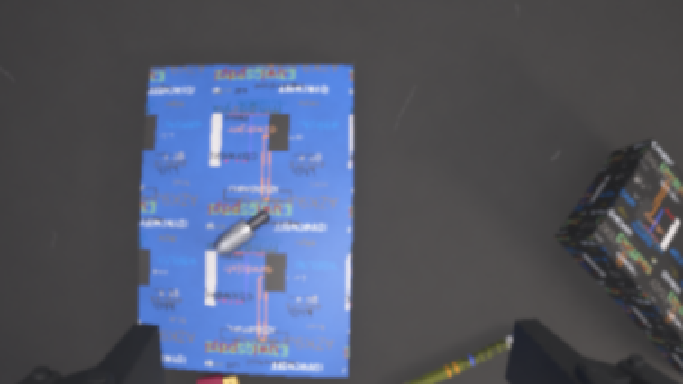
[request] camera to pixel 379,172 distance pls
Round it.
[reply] approx. 0.33 m
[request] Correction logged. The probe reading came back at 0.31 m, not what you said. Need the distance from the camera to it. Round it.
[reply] 0.31 m
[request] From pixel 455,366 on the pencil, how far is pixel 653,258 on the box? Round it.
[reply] approx. 0.14 m
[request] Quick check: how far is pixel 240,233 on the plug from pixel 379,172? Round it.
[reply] approx. 0.09 m
